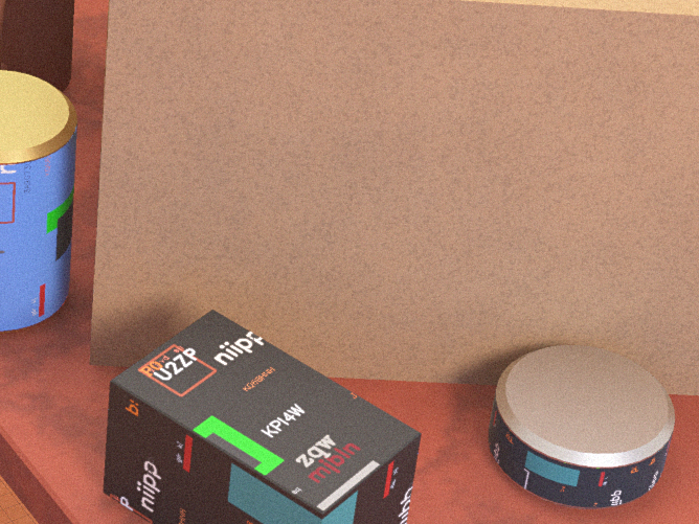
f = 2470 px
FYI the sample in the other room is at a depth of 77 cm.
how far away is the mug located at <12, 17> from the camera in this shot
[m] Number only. 1.316
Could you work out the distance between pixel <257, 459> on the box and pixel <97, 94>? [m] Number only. 0.379
